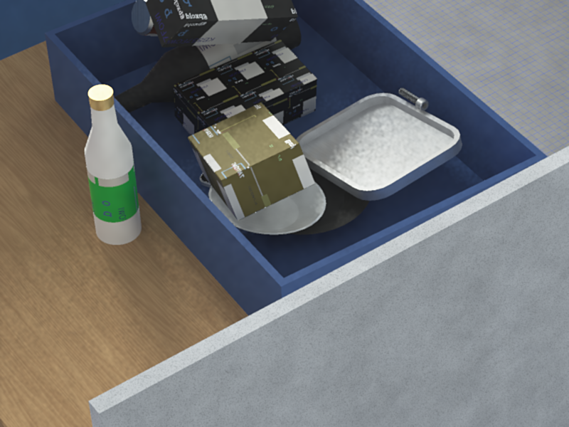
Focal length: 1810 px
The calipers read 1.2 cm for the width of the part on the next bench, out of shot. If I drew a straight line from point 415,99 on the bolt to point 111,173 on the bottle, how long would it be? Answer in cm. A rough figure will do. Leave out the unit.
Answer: 43
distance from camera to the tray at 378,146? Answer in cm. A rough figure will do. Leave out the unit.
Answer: 240
